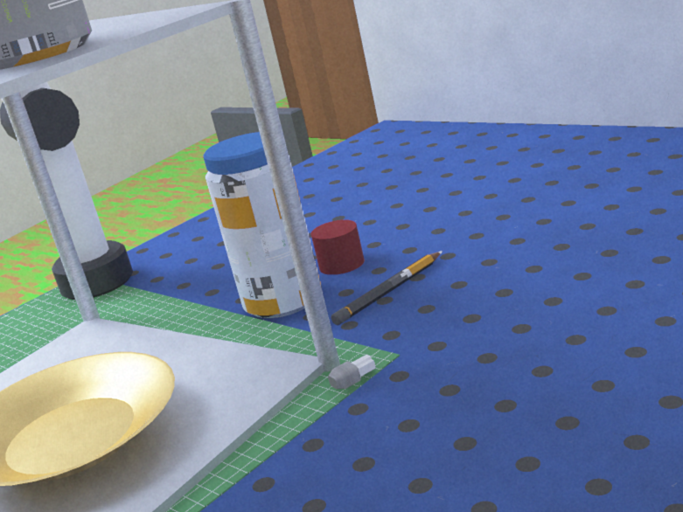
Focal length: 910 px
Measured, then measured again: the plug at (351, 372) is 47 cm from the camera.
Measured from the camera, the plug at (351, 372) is 47 cm away.
